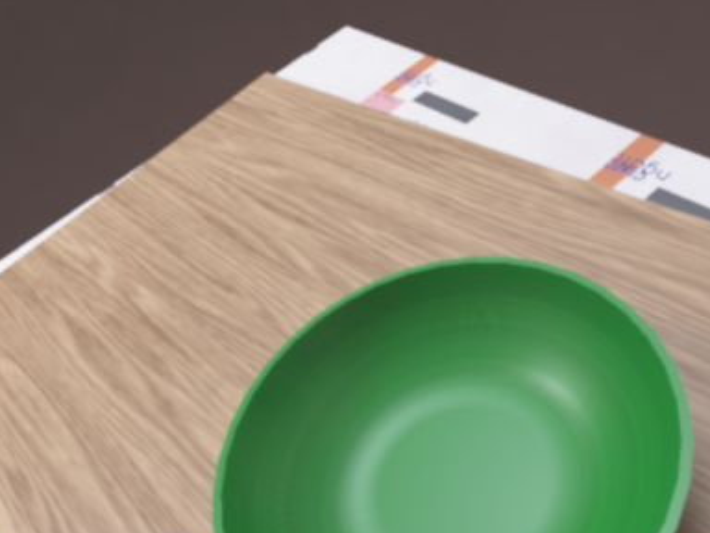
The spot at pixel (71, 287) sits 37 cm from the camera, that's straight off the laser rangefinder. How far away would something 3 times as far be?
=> 111 cm.
